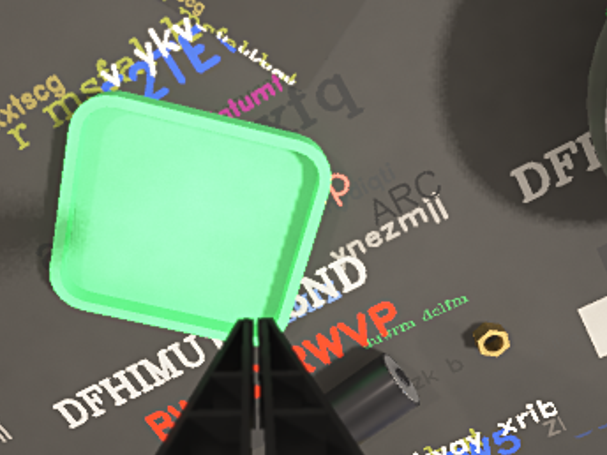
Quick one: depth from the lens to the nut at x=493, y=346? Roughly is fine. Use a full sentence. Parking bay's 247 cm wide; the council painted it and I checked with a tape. The nut at x=493, y=346 is at a depth of 27 cm.
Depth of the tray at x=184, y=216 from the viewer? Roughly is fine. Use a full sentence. Measured from the camera, the tray at x=184, y=216 is 23 cm away.
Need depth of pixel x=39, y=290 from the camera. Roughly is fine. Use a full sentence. In camera coordinates, pixel x=39, y=290 has a depth of 24 cm.
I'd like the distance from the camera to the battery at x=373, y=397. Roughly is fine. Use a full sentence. Seen from the camera, the battery at x=373, y=397 lies at a depth of 25 cm.
